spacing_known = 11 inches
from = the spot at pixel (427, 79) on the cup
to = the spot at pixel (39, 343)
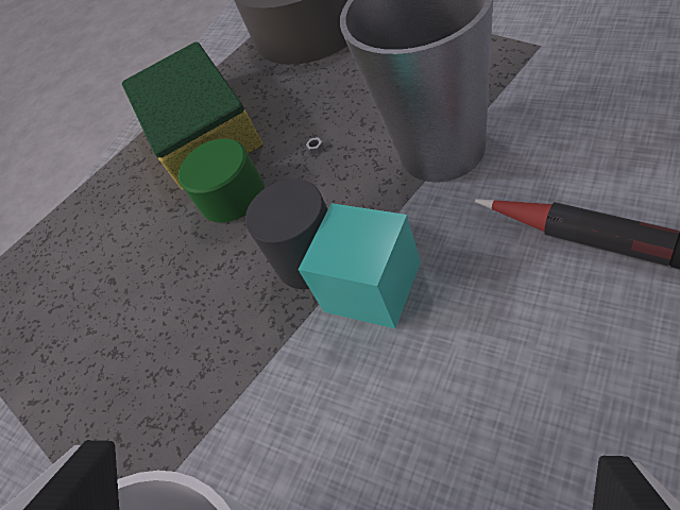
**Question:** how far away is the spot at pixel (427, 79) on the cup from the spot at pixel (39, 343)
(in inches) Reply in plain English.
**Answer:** Using the given value, 11 inches.

